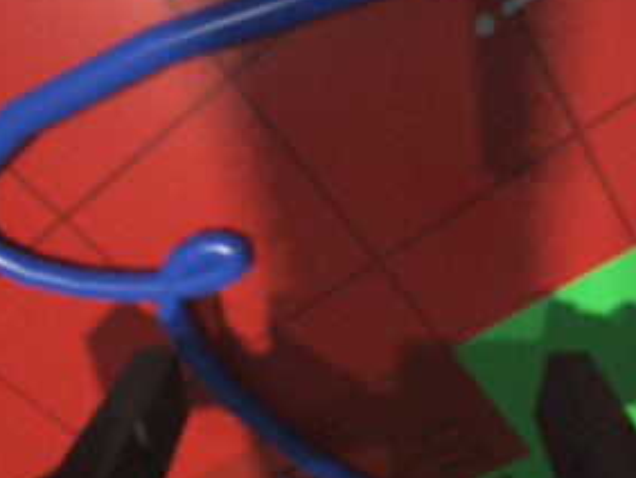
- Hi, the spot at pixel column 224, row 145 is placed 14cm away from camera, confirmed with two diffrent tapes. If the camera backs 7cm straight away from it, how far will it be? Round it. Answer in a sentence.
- It works out to 21cm.
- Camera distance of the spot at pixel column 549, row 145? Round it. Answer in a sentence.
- In camera coordinates, the spot at pixel column 549, row 145 has a depth of 14cm.
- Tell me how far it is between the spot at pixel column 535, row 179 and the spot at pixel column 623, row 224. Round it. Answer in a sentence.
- Between the spot at pixel column 535, row 179 and the spot at pixel column 623, row 224, the distance is 3cm.
